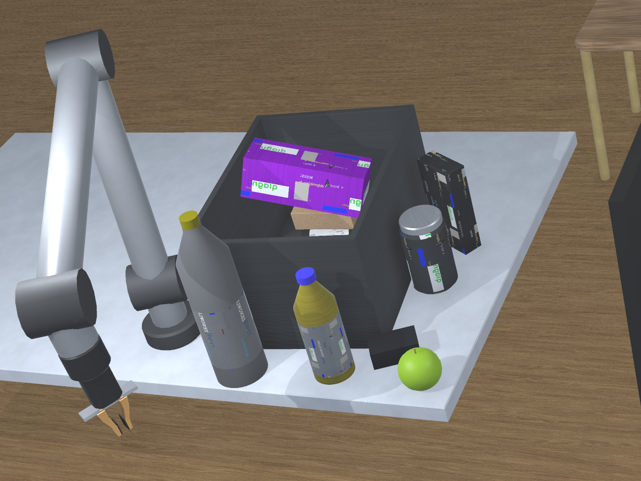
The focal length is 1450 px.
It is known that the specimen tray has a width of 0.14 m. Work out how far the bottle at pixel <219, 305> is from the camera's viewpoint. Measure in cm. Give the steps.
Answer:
Actual size ≈ 8.6 cm
Edge pixels: (191, 307), (243, 289)
Size in the image = sqrt((243 - 191)^2 + (307 - 289)^2) = 55 px
Distance from the camera = focal length * actual size / size in the image = 1450 * 8.6 / 55 = 226.7 cm
